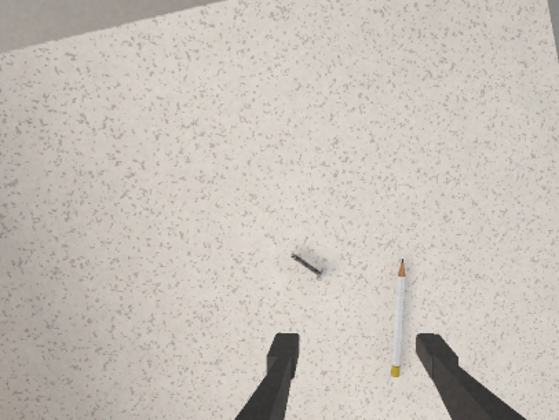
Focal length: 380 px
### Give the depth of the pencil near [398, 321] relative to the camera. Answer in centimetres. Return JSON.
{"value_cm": 42.9}

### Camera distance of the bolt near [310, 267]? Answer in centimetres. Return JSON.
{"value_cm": 41.8}

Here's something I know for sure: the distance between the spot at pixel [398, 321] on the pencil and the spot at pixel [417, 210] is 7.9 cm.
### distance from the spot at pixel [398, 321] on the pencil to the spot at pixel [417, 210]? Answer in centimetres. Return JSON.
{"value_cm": 7.9}

